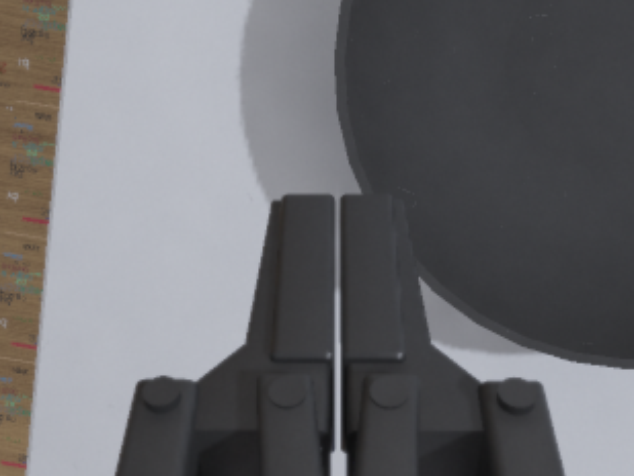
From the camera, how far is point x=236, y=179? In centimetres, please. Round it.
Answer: Approx. 31 centimetres.
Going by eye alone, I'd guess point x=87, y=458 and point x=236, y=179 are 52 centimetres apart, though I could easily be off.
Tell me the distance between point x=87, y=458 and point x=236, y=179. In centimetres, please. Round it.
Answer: Approx. 12 centimetres.
